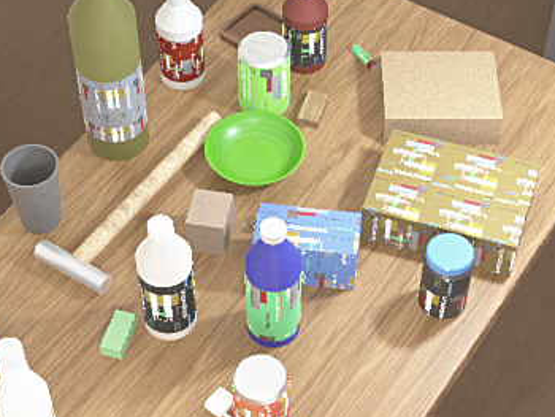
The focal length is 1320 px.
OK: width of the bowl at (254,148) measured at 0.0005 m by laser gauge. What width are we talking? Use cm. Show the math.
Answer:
0.0005 m can't be right, so I'll go by the picture.
Distance from the camera ≈ 185.4 cm
Endpoints: (205, 149), (303, 149)
Size in the image = 303 - 205 = 98 px
Physical size = distance from the camera * size in the image / focal length = 185.4 * 98 / 1320 = 13.8 cm
